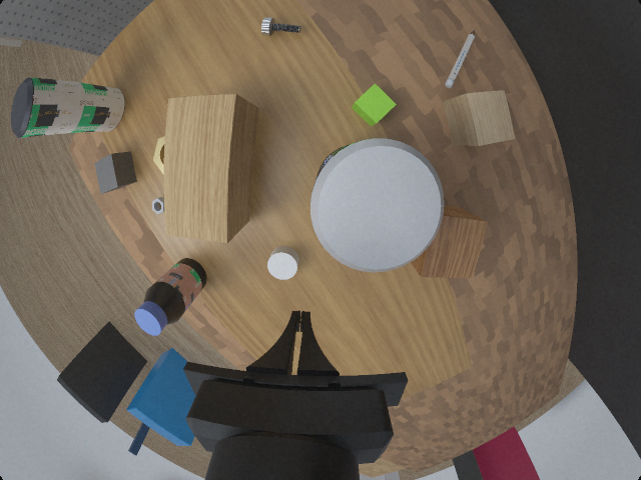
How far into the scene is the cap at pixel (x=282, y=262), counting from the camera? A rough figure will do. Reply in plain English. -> Looks like 24 centimeters.
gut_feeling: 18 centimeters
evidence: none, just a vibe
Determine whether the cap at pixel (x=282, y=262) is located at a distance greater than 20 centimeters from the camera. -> Yes
